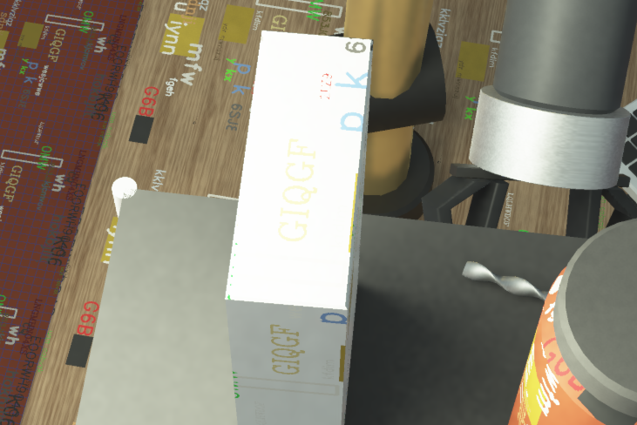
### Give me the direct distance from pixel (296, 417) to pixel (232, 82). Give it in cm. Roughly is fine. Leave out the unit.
84

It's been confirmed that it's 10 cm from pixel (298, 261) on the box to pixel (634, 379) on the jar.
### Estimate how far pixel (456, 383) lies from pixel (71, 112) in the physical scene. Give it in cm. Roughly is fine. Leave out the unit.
154

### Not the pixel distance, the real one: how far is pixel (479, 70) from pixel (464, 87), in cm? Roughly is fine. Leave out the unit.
2

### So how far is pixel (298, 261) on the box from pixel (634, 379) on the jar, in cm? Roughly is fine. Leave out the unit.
10

